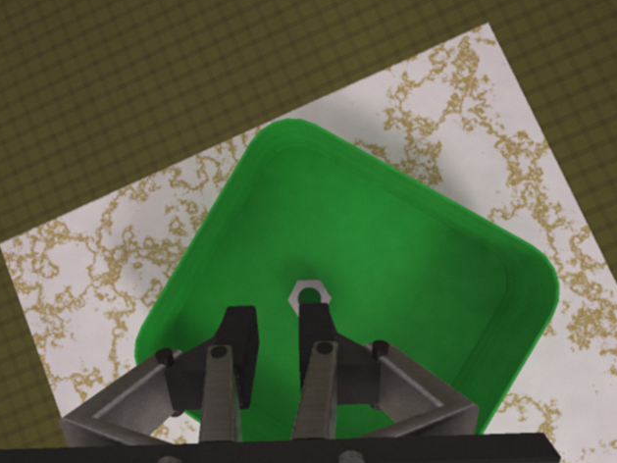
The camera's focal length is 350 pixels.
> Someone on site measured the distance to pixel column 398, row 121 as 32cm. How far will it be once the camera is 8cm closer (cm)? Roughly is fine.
It works out to 24cm.
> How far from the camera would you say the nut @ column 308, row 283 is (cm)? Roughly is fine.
That's 30cm.
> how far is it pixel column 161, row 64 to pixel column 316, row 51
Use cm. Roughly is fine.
Straight line: 51cm.
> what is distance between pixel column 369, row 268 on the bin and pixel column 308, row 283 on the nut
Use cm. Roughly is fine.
It comes to 6cm.
